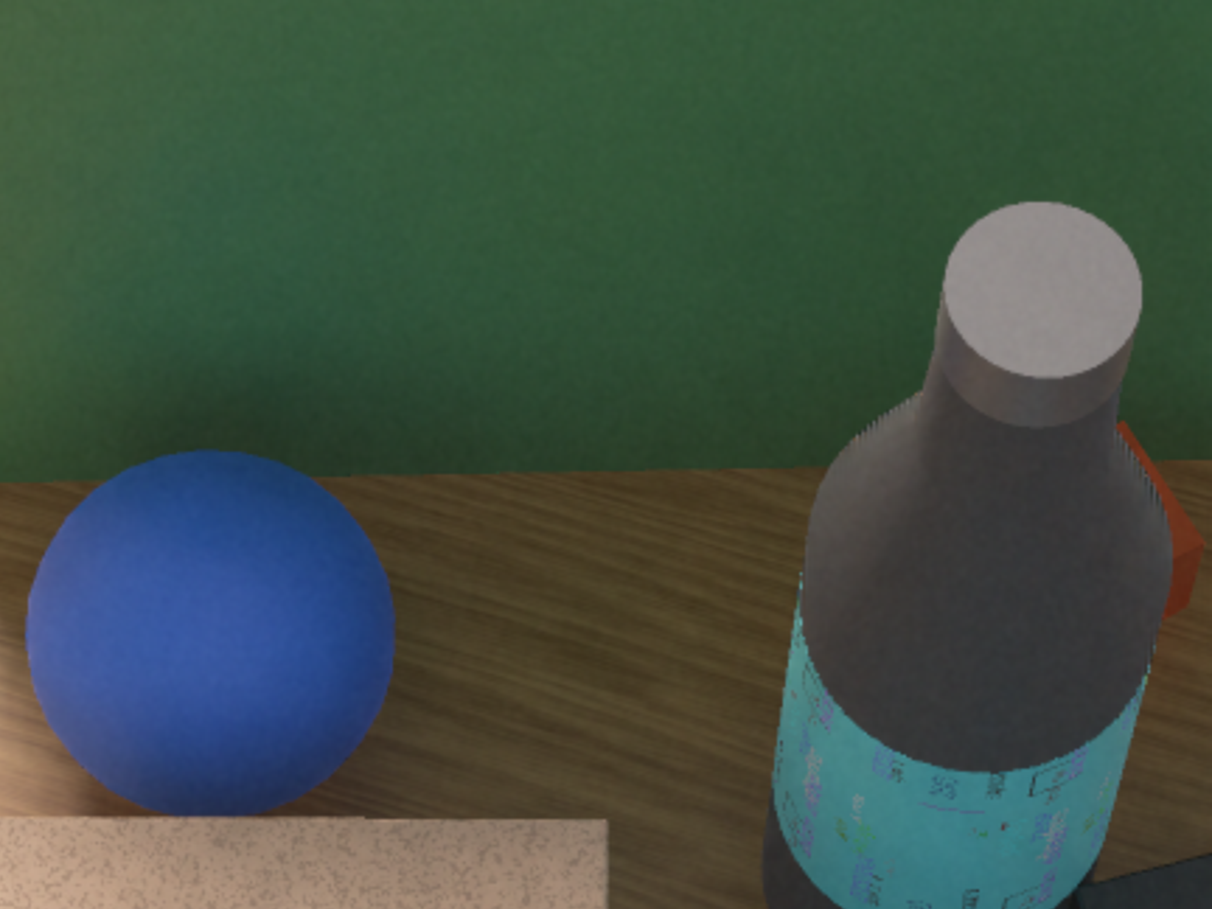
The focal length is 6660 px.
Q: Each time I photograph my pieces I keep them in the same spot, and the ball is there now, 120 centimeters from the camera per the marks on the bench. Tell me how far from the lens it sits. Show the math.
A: Distance = 120.0 cm (your figure)
So the depth is 120.0 cm.
